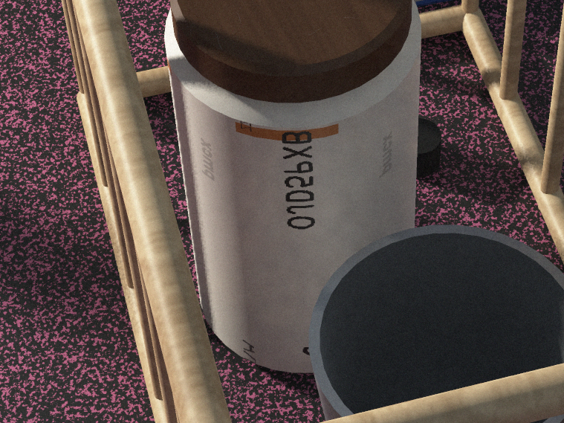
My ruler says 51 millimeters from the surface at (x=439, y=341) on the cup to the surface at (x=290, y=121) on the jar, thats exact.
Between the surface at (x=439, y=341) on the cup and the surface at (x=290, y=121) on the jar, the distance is 51 millimeters.
